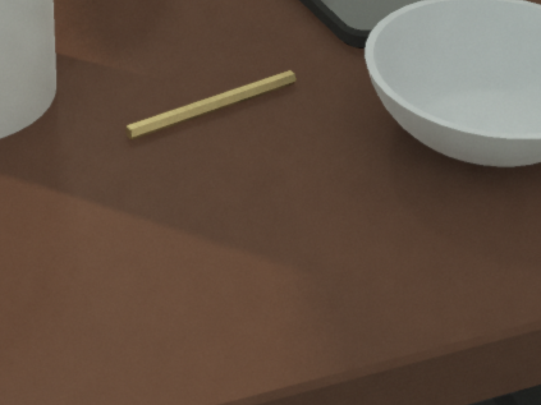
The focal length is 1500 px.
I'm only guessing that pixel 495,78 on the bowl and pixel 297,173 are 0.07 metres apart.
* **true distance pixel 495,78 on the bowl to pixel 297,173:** 0.1 metres
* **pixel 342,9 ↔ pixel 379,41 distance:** 0.06 metres
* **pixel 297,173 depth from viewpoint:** 0.53 metres
